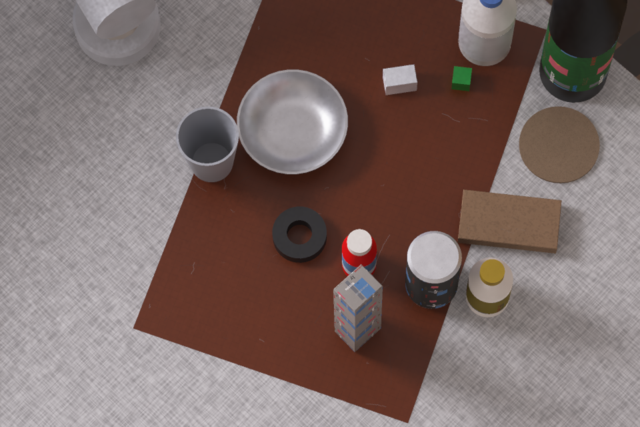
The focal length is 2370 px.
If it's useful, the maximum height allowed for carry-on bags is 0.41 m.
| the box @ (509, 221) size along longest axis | 0.12 m. |
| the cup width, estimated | 0.08 m. |
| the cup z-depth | 3.03 m. |
